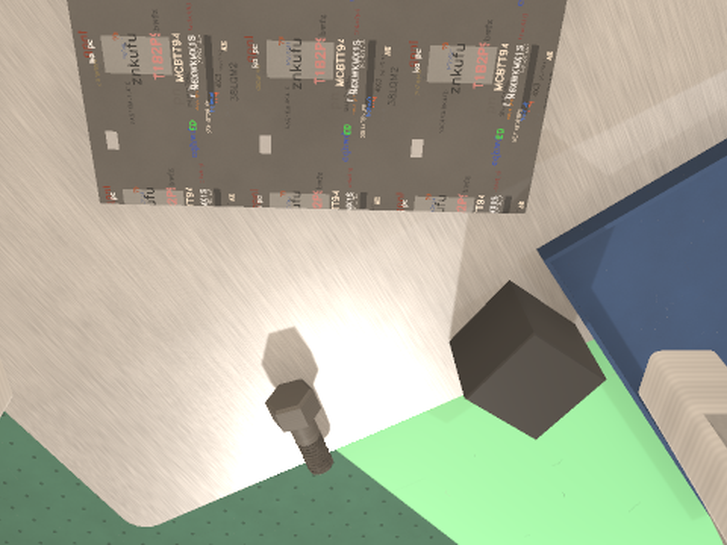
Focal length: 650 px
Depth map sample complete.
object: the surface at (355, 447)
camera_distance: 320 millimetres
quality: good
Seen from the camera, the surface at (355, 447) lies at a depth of 320 millimetres.
